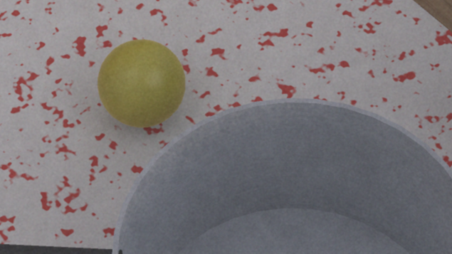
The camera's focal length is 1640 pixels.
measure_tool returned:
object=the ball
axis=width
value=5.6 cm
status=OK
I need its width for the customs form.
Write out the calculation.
True span ≈ 5.6 cm (as stated)
No estimate is needed, so the answer is 5.6 cm.
